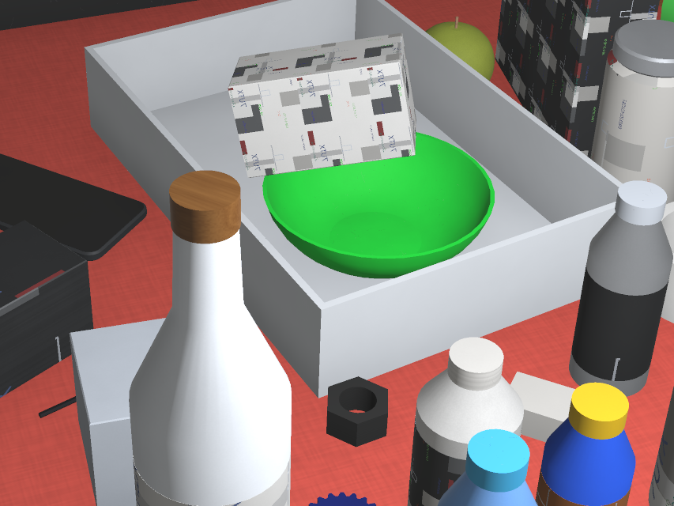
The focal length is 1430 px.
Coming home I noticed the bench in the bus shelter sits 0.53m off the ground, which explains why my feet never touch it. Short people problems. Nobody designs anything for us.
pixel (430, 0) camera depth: 1.403m
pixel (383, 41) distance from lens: 1.044m
